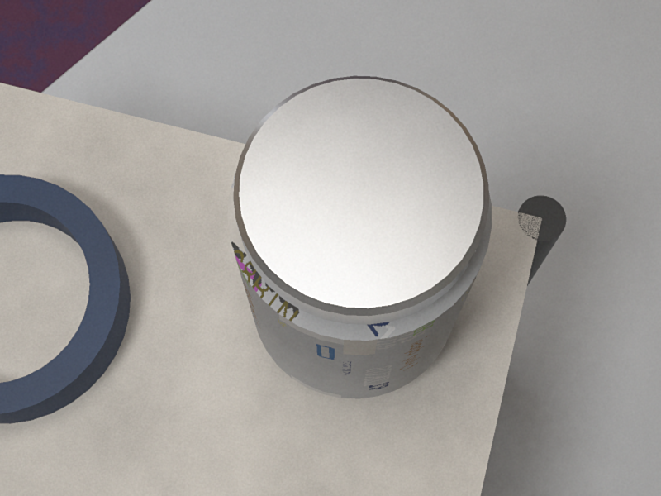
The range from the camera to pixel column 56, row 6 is 1.62 metres.
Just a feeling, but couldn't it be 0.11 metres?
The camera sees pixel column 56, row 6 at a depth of 1.62 metres.
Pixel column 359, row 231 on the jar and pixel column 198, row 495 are 0.16 metres apart.
